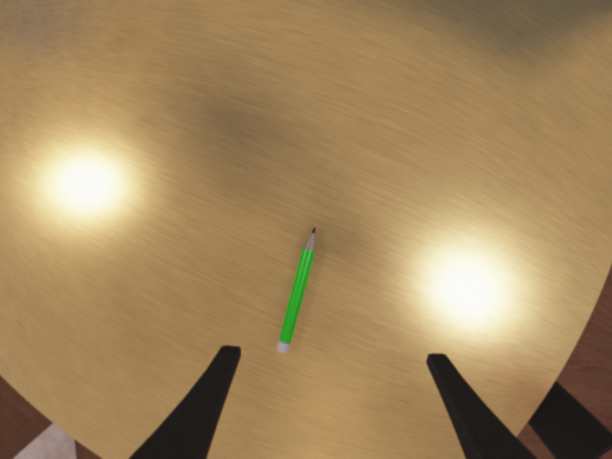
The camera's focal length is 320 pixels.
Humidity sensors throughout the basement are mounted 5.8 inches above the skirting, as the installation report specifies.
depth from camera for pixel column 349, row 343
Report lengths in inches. 9.4 inches.
